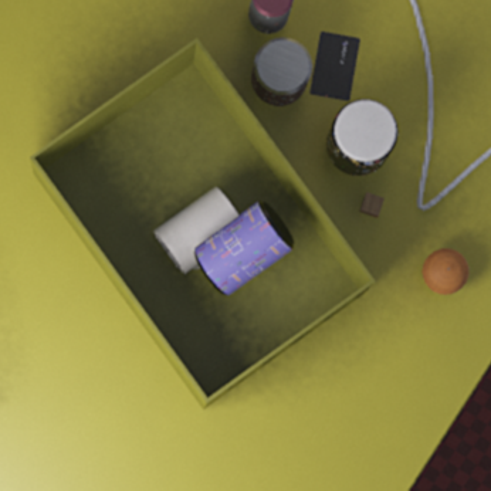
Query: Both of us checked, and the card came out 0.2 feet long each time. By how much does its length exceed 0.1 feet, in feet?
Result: 0.1 feet
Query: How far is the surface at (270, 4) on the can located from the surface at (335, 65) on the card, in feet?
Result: 0.4 feet
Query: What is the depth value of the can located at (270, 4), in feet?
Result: 9.6 feet
